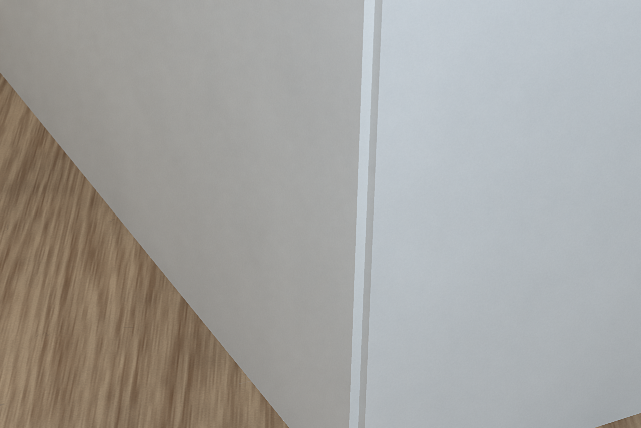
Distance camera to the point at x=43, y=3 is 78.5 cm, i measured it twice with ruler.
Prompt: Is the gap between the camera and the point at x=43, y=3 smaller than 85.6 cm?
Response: yes

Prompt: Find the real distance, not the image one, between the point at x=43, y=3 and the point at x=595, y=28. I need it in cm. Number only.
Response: 32.7

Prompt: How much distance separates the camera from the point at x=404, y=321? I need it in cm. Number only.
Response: 55.9

